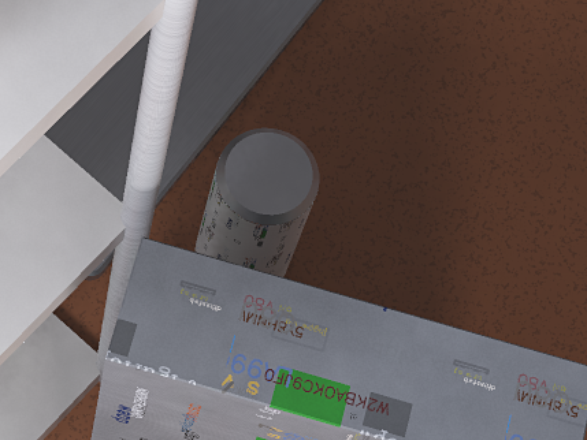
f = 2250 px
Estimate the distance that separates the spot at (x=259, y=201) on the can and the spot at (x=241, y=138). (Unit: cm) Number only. 3.5
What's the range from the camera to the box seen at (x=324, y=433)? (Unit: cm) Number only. 93.4
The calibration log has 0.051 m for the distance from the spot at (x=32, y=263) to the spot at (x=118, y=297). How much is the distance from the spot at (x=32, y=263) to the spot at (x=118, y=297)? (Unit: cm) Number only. 5.1
